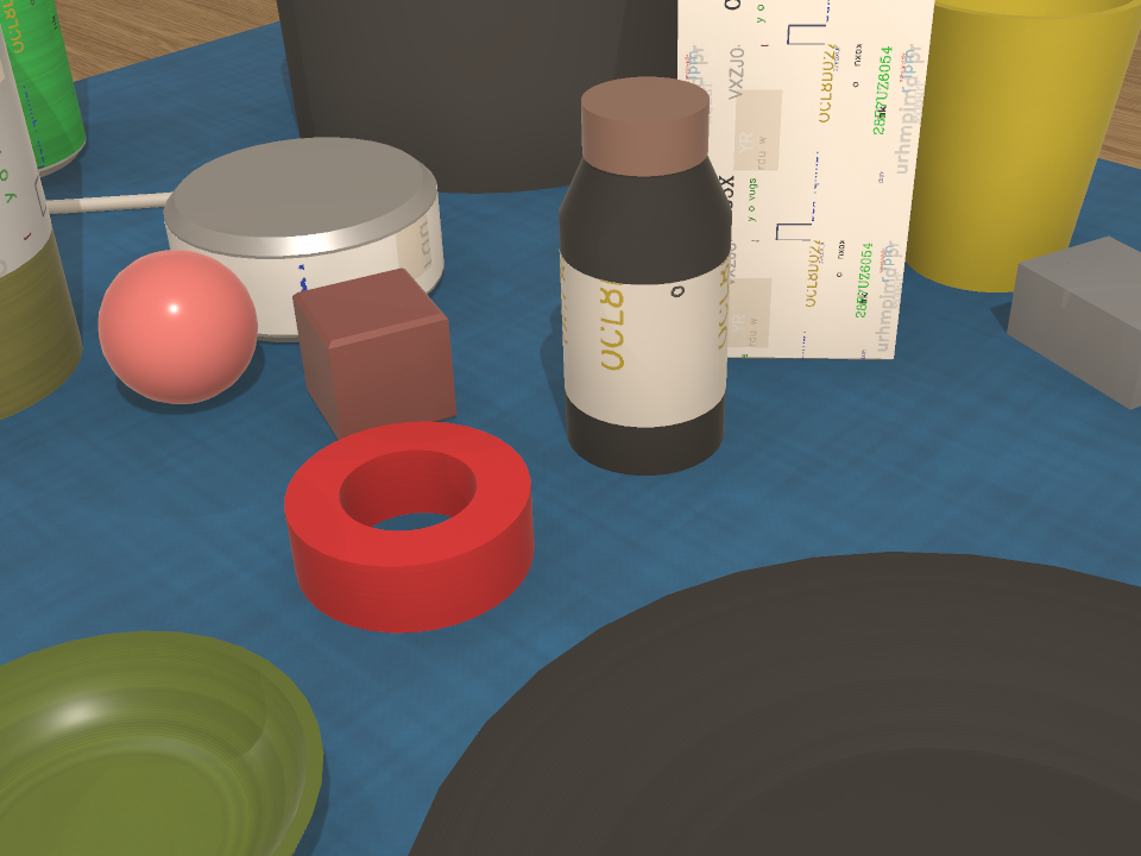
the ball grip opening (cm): 4.1
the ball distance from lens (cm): 36.5
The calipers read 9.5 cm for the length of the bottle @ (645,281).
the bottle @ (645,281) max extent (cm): 9.5
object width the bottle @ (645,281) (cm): 3.9
